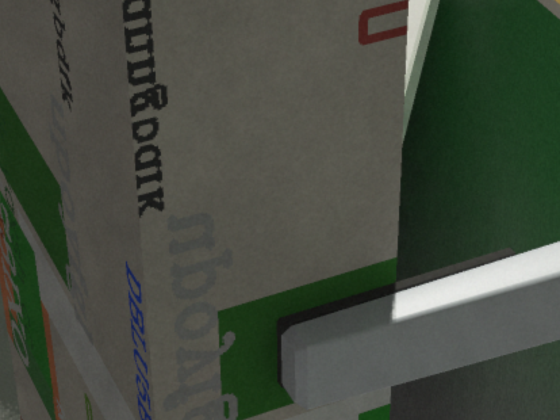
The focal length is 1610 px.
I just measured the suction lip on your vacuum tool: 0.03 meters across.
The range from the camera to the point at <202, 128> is 0.202 meters.
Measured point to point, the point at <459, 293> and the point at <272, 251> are 0.029 meters apart.
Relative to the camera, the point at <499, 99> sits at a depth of 2.414 meters.
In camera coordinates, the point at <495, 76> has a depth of 2.484 meters.
